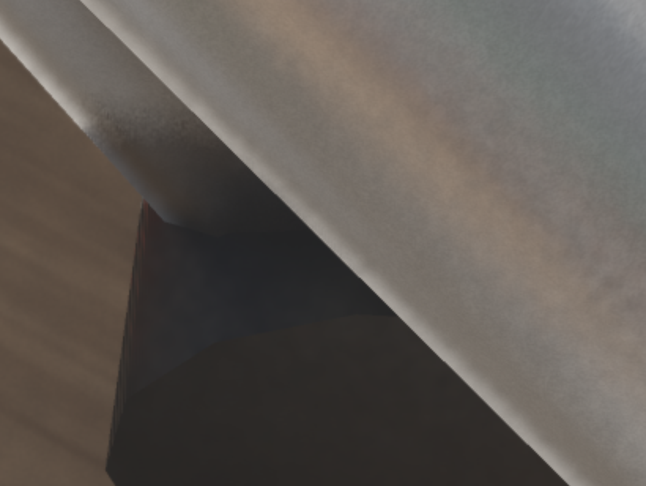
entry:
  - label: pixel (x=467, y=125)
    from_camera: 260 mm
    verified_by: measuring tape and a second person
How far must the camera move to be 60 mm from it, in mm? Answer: 200 mm
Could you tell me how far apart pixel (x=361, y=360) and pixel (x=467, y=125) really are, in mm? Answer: Approx. 69 mm
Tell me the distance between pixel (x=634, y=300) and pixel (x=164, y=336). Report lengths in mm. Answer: Approx. 77 mm
